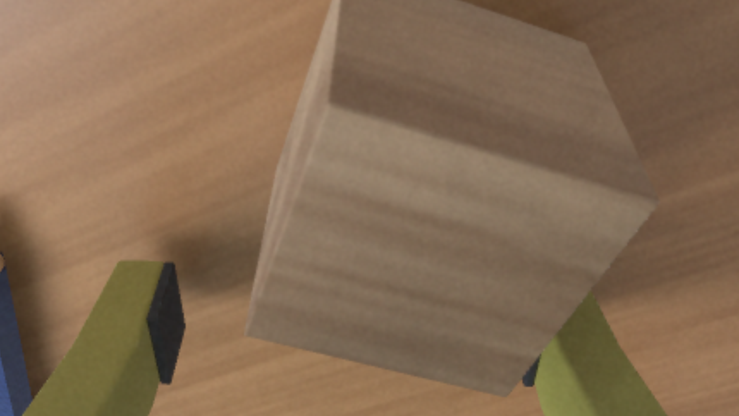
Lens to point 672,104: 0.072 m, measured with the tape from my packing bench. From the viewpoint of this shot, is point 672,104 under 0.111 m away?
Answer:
Yes
